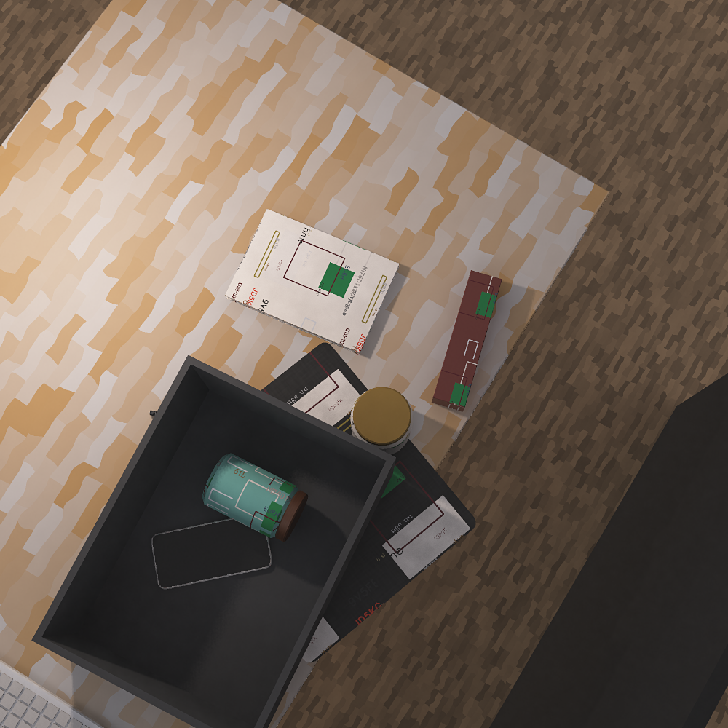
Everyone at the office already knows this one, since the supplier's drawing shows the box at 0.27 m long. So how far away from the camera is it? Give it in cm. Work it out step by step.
Real span ~ 27.0 cm (from the question)
Opposite edges: (447, 407), (486, 274)
Span in pixels = sqrt((486 - 447)**2 + (407 - 274)**2) = 139 px
Focal length ~ 1070 px
Depth = focal length * real span / span in pixels = 1070 * 27.0 / 139 = 207.8 cm
